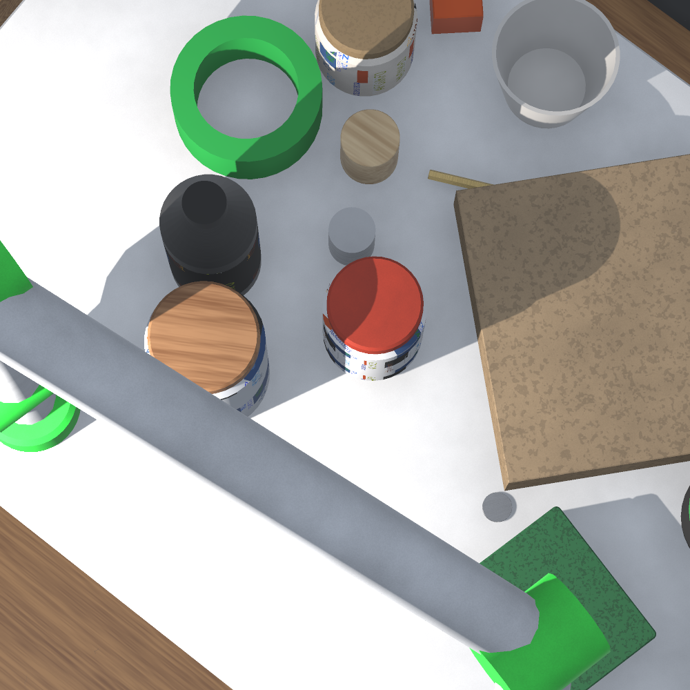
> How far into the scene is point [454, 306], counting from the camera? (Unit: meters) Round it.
1.8 meters.
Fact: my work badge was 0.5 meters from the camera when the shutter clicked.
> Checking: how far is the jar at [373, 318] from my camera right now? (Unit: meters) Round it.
1.7 meters.
